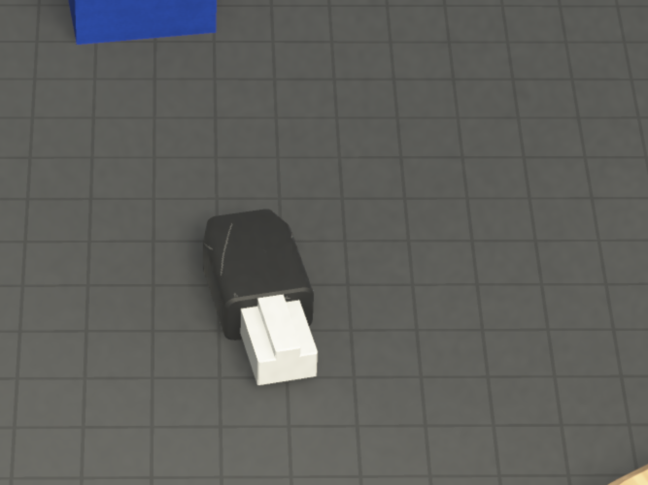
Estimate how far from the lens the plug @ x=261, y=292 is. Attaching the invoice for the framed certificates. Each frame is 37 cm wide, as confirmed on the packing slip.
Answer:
53.9 cm
